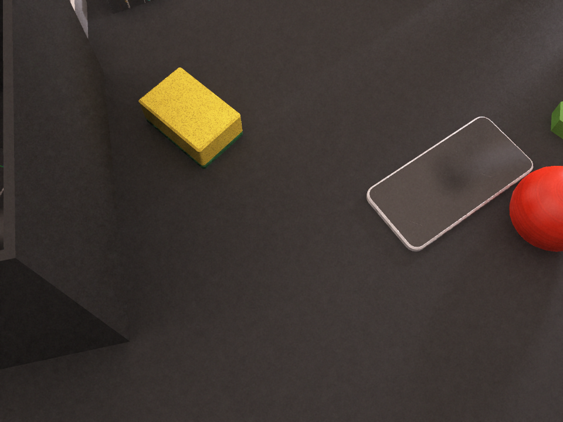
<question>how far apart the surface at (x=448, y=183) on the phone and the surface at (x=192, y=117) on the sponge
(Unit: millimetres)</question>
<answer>257 millimeters</answer>
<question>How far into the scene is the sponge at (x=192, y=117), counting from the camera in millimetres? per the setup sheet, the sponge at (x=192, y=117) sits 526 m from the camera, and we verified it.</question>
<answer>Roughly 526 millimeters. The 526 m figure must have the wrong number or unit.</answer>
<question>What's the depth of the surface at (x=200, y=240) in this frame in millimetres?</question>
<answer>513 millimeters</answer>
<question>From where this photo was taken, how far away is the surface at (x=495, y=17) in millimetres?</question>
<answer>623 millimeters</answer>
